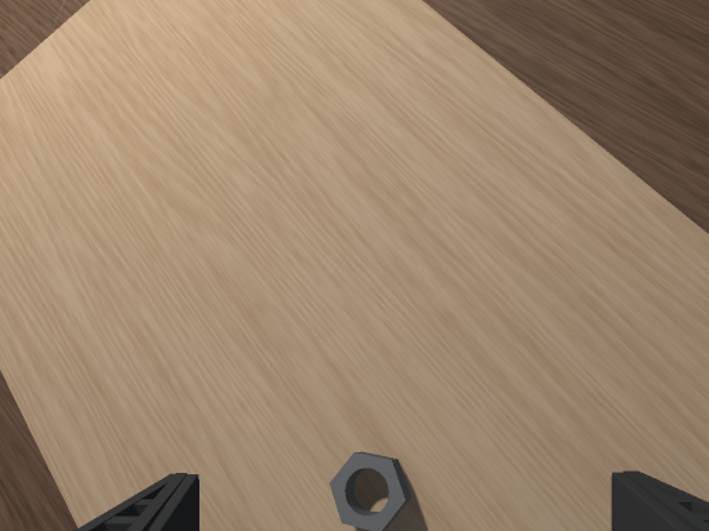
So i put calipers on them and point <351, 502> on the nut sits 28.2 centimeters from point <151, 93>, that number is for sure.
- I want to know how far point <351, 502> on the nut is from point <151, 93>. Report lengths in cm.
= 28.2
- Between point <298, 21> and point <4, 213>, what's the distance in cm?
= 23
